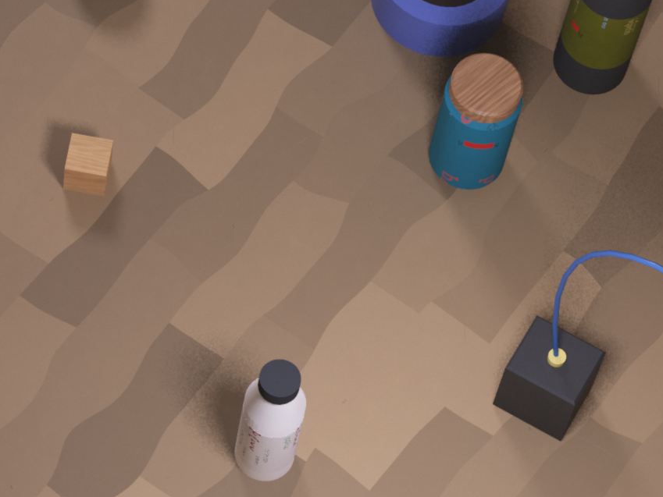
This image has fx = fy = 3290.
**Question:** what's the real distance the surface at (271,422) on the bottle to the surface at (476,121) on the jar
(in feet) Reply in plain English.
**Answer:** Measured in 3D, the distance from the surface at (271,422) on the bottle to the surface at (476,121) on the jar is 1 ft.

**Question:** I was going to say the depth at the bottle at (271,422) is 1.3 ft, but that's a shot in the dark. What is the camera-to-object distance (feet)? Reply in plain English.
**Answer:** Along the camera's viewing axis, the bottle at (271,422) is 7.7 ft out.

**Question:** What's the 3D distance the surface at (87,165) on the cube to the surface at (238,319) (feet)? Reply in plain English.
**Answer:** As the crow flies, the surface at (87,165) on the cube to the surface at (238,319) is 0.5 ft.

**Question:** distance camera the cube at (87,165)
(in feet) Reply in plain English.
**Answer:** The camera sees the cube at (87,165) at a depth of 8.3 ft.

